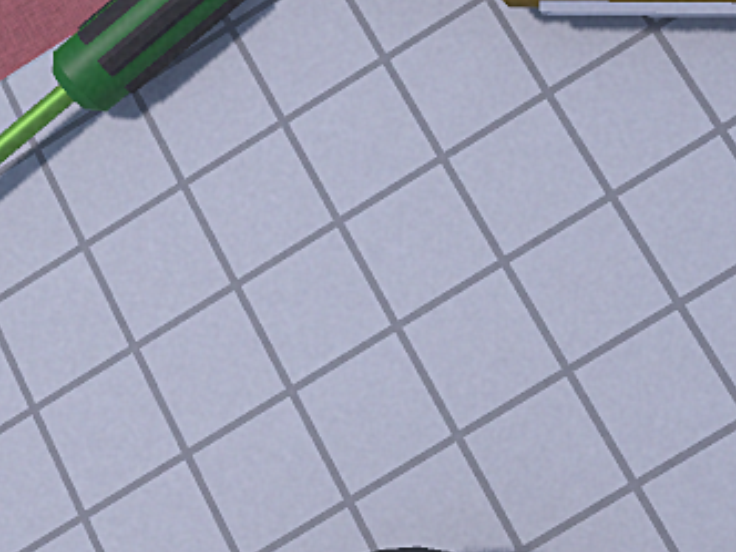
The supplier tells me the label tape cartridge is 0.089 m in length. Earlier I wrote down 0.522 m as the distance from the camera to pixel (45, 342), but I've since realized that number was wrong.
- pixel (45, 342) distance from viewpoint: 0.323 m
